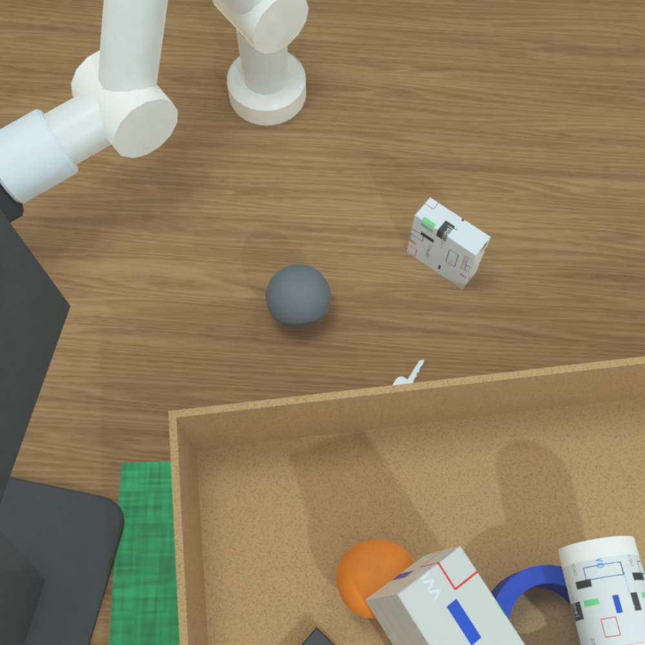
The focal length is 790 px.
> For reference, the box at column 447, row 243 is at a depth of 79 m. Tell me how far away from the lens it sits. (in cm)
79 m can't be right. It looks like about 79.3 cm.
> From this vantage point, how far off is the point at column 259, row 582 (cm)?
around 73.1 cm
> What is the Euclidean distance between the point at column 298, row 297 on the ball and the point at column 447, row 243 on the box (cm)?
around 15.9 cm
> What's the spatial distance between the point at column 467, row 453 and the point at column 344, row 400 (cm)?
around 16.5 cm
